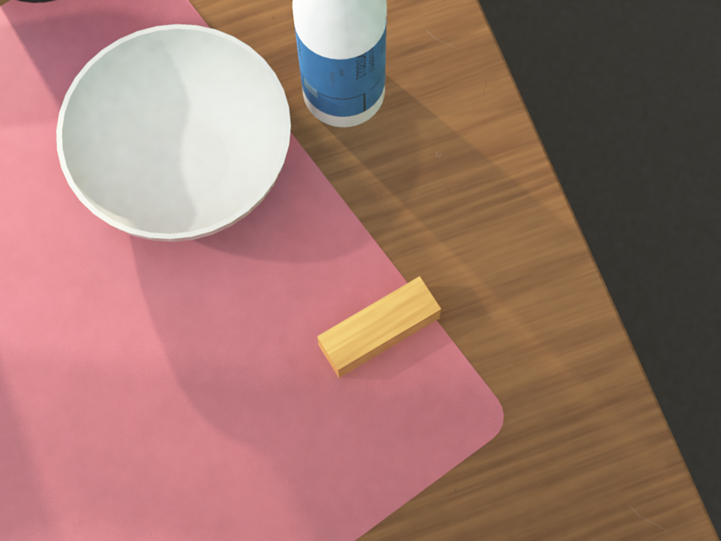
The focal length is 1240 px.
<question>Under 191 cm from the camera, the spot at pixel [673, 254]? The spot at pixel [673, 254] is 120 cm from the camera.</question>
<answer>yes</answer>
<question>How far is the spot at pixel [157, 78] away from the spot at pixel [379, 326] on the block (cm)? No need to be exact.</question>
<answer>Between the spot at pixel [379, 326] on the block and the spot at pixel [157, 78], the distance is 17 cm.</answer>
